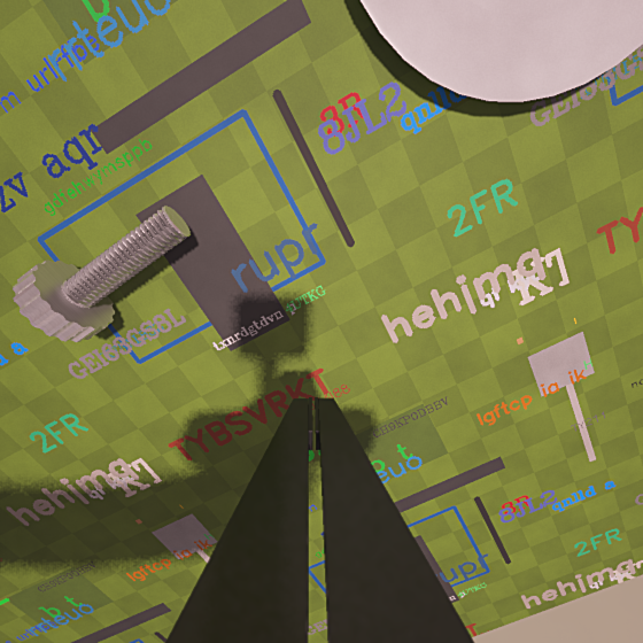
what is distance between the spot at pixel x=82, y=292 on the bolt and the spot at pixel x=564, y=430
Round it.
Approx. 36 centimetres
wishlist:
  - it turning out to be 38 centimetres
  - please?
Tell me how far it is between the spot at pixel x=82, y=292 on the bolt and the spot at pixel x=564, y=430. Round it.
Approx. 36 centimetres
